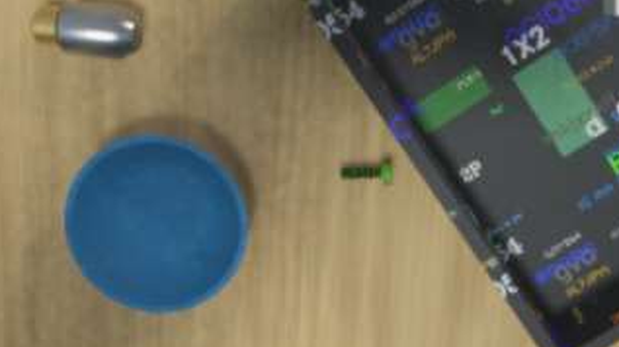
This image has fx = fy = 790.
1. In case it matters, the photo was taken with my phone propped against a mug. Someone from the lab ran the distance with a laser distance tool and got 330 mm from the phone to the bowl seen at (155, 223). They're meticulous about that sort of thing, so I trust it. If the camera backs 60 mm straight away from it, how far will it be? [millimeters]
390
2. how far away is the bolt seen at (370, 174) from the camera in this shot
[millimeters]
313
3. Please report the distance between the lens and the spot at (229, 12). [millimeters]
311
